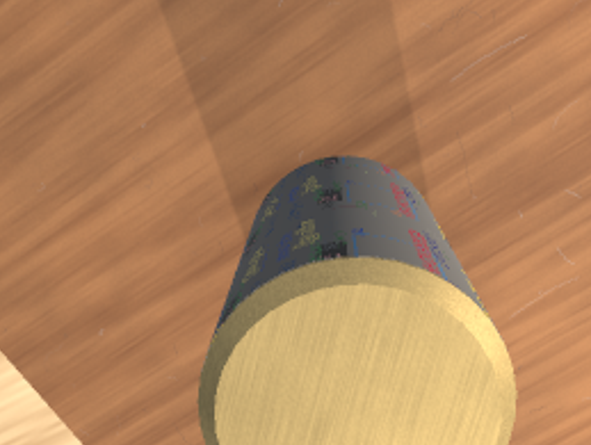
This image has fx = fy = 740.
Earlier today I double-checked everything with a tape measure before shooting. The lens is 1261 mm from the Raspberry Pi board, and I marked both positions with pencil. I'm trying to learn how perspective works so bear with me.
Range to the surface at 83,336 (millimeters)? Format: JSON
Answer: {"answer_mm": 278}
